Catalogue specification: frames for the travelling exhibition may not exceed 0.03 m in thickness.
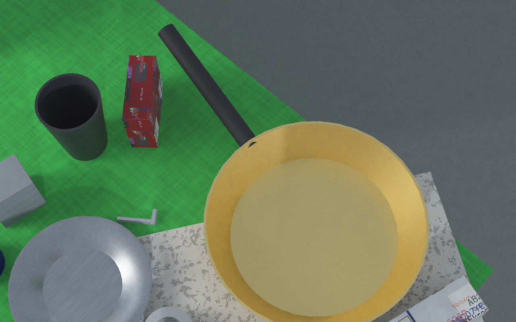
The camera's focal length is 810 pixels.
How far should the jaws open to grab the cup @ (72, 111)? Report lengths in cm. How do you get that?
Depth ≈ 87.3 cm
Edges: (53, 135), (100, 94)
Apparent span = √((100 - 53)² + (135 - 94)²) = 62 px
Actual span = depth · apparent span / focal length = 87.3 · 62 / 810 = 6.7 cm
